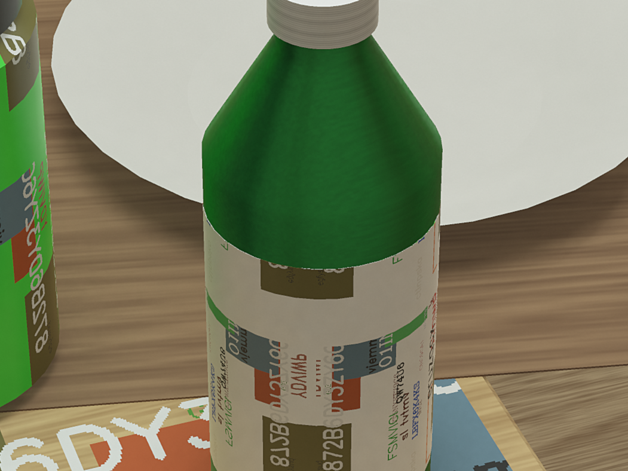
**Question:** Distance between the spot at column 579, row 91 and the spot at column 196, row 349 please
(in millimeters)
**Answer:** 196 mm

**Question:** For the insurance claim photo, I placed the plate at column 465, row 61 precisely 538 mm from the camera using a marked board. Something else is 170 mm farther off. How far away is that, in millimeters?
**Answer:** 708 mm

